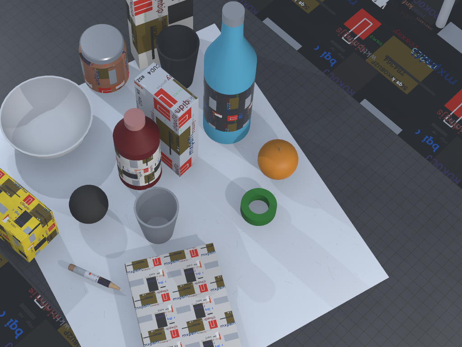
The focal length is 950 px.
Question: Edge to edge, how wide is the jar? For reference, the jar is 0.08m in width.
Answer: 0.08m

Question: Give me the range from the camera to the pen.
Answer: 1.55m from the camera.

